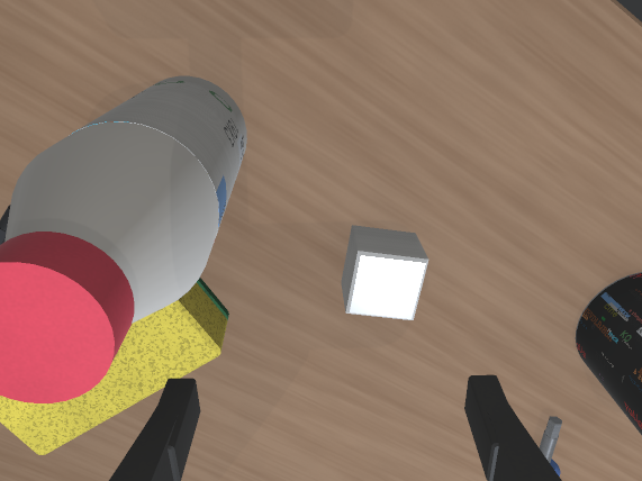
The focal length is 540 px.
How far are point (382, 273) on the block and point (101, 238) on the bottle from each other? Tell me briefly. From point (382, 273) on the block to point (101, 238) on the bottle it is 5.7 in.
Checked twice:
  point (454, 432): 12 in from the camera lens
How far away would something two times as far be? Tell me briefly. That comes to 24 in.
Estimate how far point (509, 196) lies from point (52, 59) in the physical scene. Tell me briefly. The direct distance between point (52, 59) and point (509, 196) works out to 8 in.
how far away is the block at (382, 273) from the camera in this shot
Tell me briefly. The block at (382, 273) is at a depth of 8.9 in.
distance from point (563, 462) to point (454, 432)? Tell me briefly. Measured point to point, point (563, 462) and point (454, 432) are 2.8 in apart.
